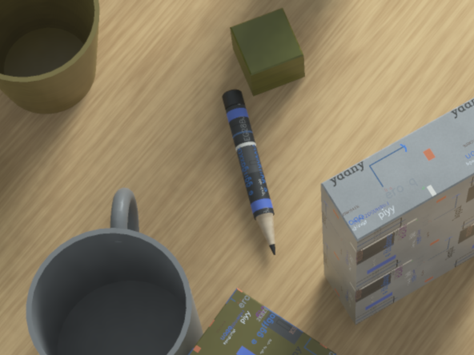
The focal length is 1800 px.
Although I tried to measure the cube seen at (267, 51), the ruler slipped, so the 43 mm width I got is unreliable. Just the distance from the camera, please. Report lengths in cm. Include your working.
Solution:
Actual size ≈ 3.8 cm
Endpoints: (239, 62), (296, 40)
Size in pixels = √((296 - 239)² + (62 - 40)²) = 61 px
Depth = focal length × actual size / size in pixels = 1800 × 3.8 / 61 = 112.1 cm
